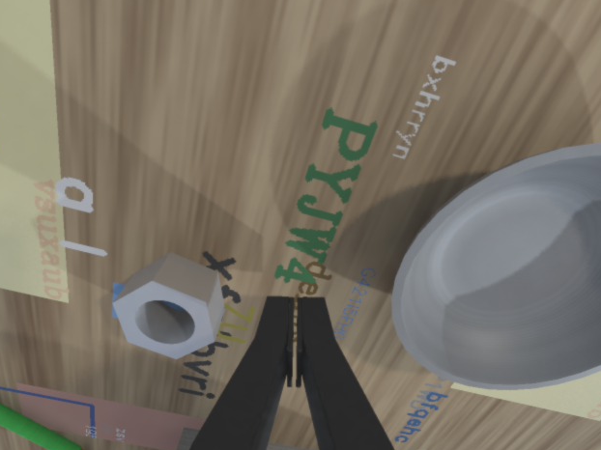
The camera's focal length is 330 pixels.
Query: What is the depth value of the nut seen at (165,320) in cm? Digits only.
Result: 13
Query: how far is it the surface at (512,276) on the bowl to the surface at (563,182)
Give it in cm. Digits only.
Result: 3.7
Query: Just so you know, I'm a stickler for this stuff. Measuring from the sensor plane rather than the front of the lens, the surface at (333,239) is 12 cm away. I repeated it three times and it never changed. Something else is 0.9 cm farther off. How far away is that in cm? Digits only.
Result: 12.9
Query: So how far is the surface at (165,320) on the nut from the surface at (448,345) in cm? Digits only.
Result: 10.8
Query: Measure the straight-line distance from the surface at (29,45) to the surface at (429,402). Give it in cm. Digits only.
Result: 20.6
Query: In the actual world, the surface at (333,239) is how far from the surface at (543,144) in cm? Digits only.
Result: 7.1
